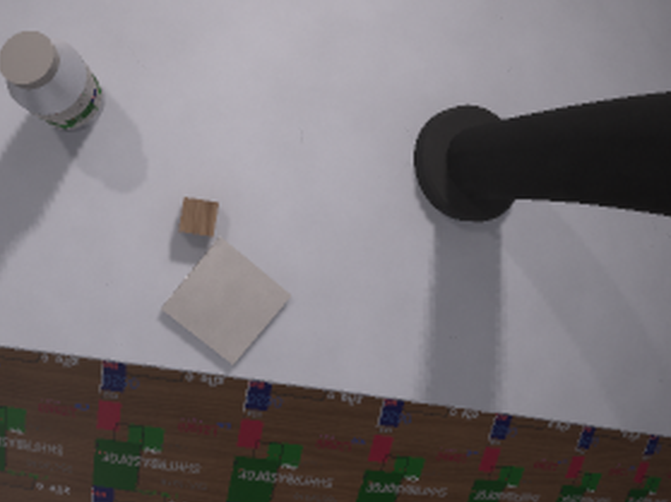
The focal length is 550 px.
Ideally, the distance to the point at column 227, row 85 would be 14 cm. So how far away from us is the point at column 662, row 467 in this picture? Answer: 149.3 cm.
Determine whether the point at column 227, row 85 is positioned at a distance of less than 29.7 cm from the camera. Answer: No.
